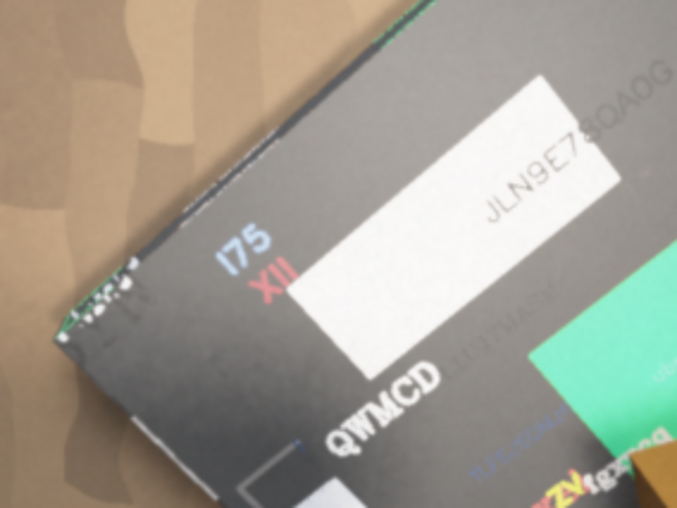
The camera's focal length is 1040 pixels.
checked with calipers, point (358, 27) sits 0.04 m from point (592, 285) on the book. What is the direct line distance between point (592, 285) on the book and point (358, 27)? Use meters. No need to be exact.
0.04 m.
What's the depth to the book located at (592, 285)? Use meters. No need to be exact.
Roughly 0.12 m.
